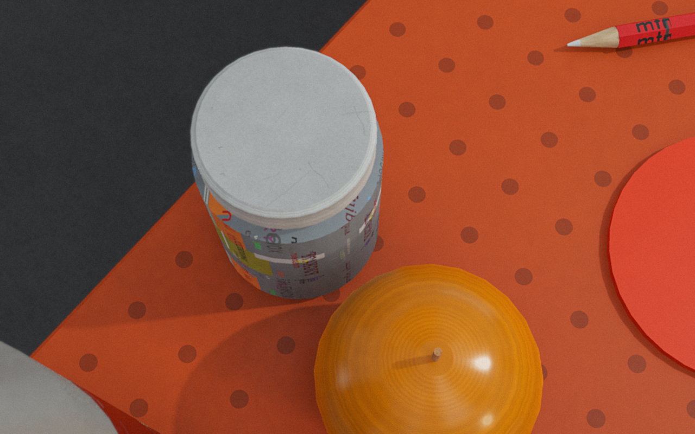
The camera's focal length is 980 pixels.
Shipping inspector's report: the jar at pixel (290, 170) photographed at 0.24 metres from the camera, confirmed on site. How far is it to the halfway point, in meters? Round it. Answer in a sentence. That would be 0.12 metres.
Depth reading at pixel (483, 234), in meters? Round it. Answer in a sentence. Along the camera's viewing axis, pixel (483, 234) is 0.32 metres out.
